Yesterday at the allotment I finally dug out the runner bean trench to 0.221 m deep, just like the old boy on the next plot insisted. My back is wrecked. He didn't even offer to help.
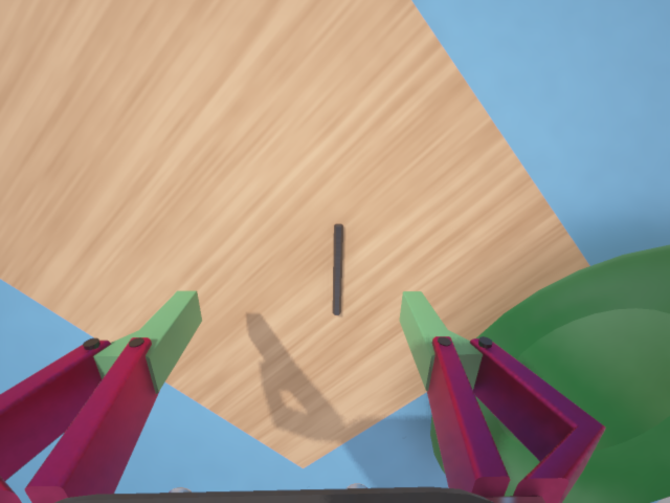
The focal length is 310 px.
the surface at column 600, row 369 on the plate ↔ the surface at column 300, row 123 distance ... 0.249 m
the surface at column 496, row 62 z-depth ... 0.14 m
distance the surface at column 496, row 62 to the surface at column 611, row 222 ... 0.112 m
